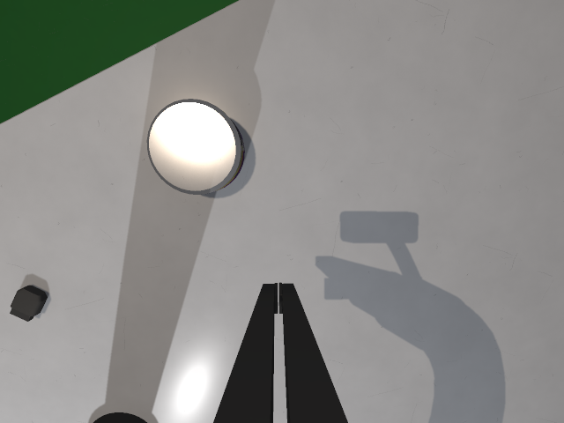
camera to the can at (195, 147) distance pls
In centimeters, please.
20.4
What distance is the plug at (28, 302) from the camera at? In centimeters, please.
25
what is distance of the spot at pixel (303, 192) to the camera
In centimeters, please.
24.9
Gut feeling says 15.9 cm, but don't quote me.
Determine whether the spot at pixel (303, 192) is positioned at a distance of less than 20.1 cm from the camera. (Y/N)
N
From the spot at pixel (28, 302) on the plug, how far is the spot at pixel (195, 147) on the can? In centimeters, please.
26
